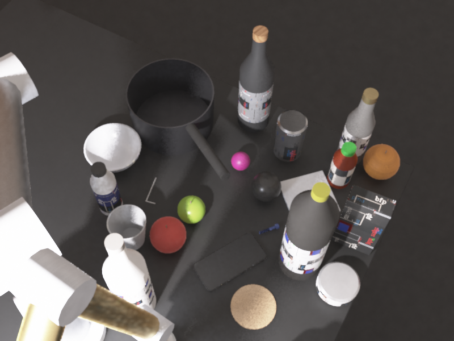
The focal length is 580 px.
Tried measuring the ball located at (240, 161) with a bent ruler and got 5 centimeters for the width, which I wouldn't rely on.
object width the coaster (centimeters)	9
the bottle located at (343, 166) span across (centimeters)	5
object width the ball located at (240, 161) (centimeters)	4
